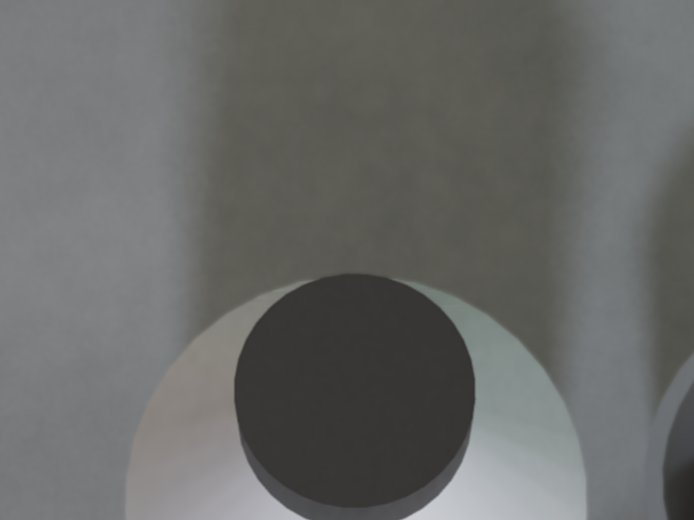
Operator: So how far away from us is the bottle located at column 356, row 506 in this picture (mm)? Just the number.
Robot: 412
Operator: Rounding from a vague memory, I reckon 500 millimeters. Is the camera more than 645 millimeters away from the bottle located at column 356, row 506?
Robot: No.
